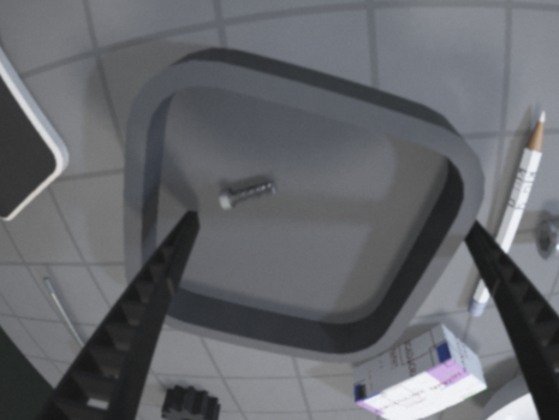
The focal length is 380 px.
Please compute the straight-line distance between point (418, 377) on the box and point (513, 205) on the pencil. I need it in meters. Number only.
0.099
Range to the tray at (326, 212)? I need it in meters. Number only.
0.149
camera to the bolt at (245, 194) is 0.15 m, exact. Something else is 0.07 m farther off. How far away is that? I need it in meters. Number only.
0.22
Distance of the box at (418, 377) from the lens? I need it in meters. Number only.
0.185
